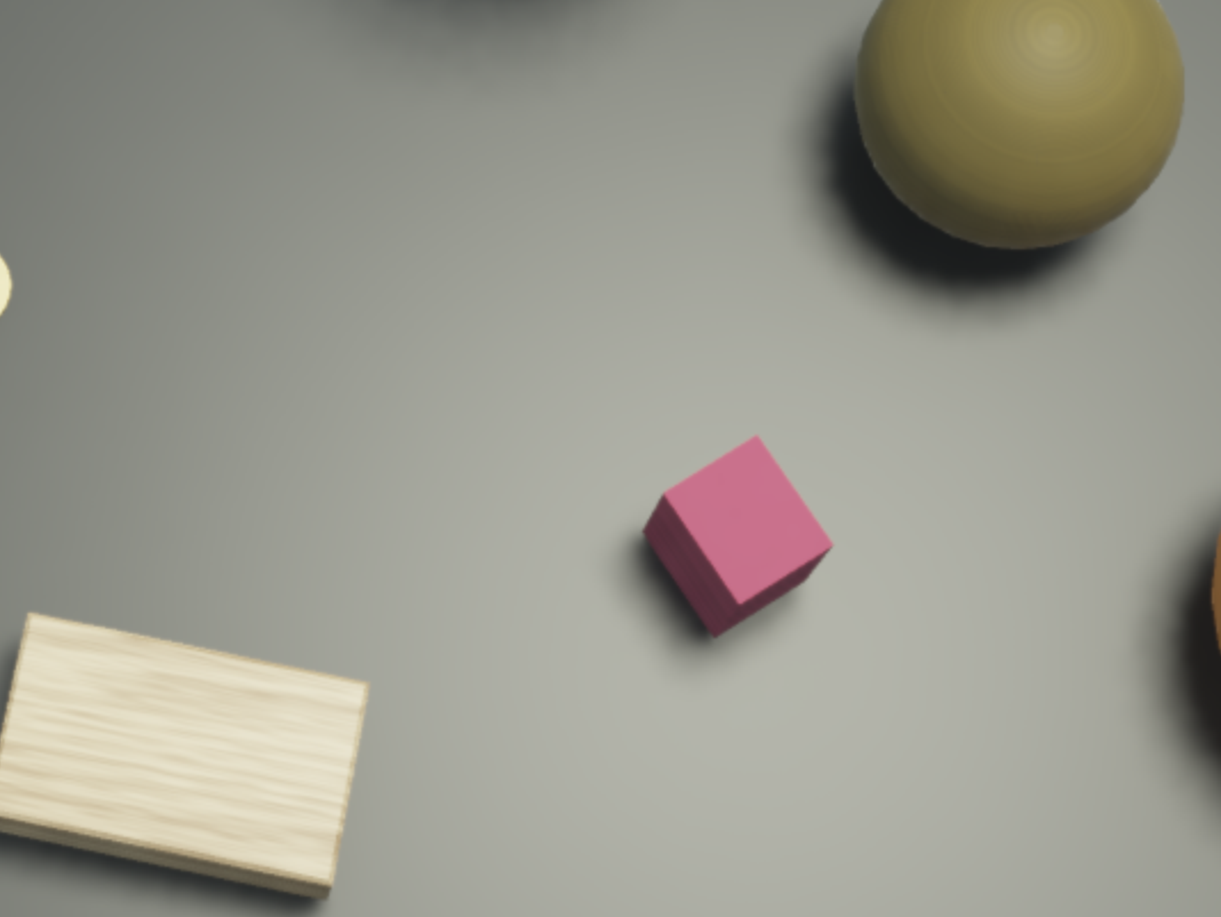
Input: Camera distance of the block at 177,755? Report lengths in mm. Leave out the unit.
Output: 721
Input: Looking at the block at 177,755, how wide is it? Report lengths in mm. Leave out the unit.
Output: 43
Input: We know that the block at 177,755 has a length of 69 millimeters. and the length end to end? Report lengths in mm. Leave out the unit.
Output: 69
